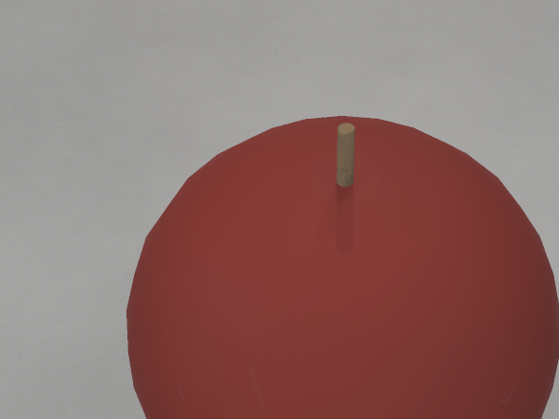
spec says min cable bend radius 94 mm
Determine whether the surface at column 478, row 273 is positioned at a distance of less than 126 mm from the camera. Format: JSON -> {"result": false}
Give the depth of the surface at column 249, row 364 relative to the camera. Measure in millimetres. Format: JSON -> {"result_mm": 185}
